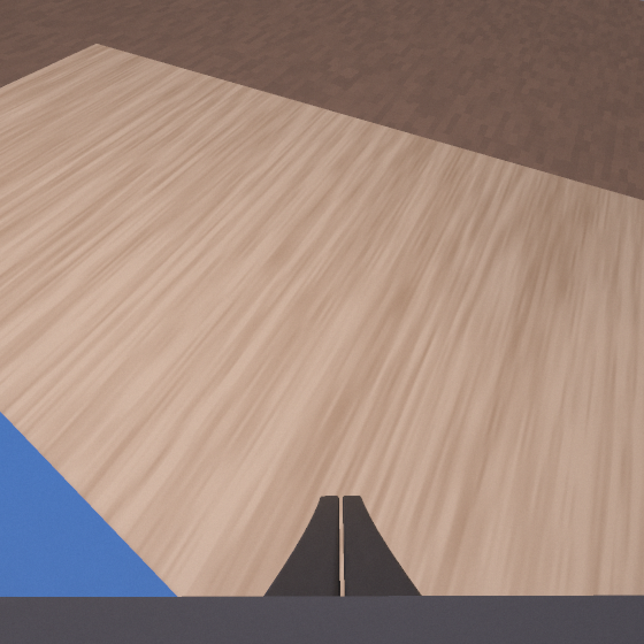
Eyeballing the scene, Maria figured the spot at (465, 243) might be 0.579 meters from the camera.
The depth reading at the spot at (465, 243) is 0.413 meters.
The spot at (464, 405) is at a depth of 0.31 meters.
